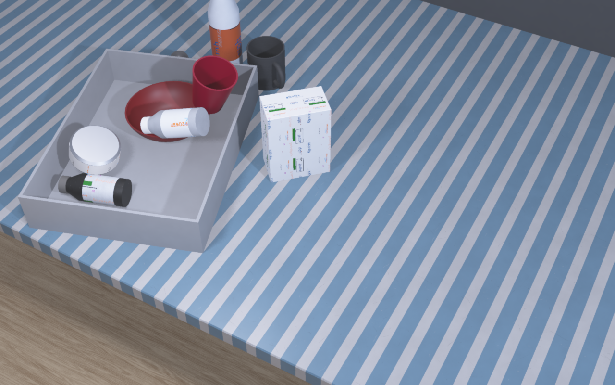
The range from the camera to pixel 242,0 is 1.81 m.
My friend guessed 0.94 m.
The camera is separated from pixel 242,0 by 1.81 m.
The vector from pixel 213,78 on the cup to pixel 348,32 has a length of 0.38 m.
